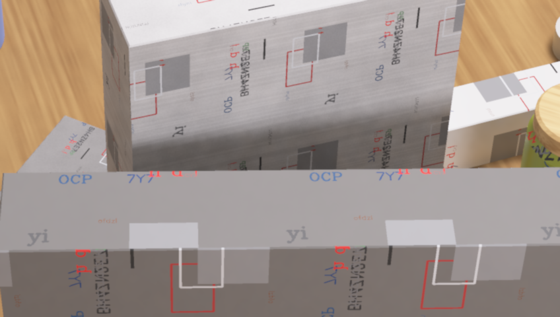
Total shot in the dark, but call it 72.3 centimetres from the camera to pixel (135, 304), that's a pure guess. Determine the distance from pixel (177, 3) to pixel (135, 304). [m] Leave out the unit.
0.16
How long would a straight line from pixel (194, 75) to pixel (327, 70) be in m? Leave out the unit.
0.078
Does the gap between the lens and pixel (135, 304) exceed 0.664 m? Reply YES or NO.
YES
